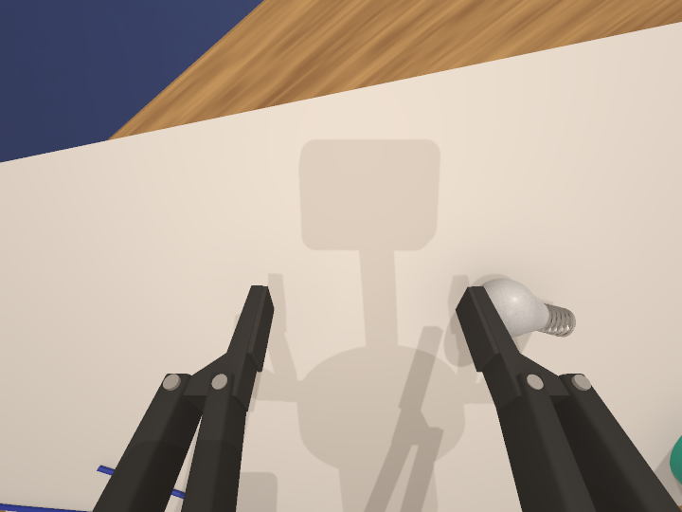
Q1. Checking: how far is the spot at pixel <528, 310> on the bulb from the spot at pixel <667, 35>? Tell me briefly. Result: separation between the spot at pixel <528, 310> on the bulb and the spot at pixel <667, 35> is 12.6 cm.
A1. I get 12.6 cm.

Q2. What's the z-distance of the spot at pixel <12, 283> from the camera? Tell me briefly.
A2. That's 14.4 cm.

